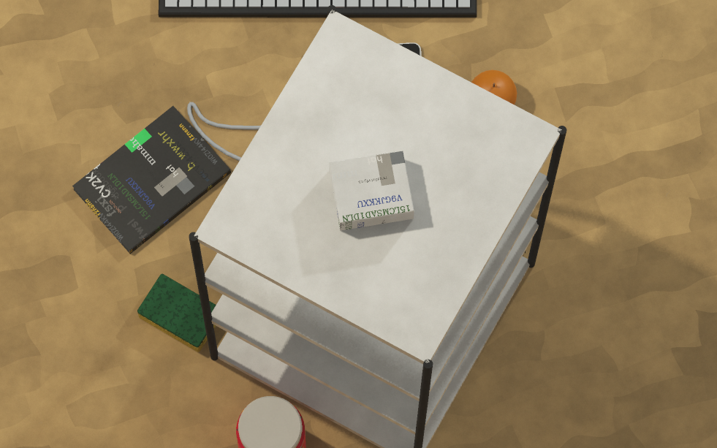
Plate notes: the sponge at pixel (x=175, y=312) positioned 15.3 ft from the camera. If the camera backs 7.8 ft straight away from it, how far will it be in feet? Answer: 23.1
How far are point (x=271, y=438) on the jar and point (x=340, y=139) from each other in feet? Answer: 2.1
